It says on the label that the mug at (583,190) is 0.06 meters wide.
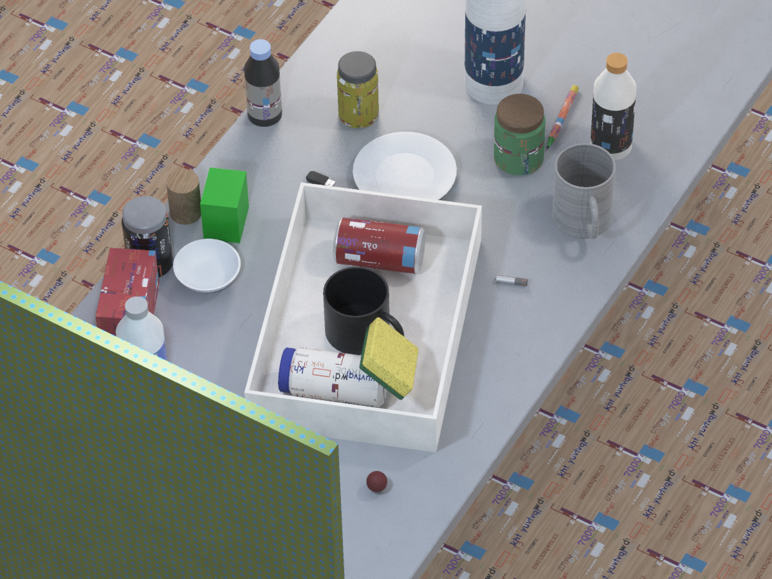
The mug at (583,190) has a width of 0.06 meters.
